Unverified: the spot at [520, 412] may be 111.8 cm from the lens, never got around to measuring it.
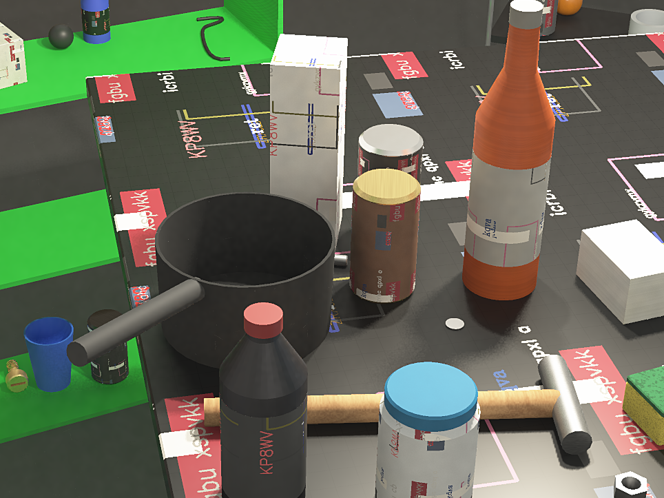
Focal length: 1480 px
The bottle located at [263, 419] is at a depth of 114.6 cm.
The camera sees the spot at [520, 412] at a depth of 131 cm.
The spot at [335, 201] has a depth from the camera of 151.8 cm.
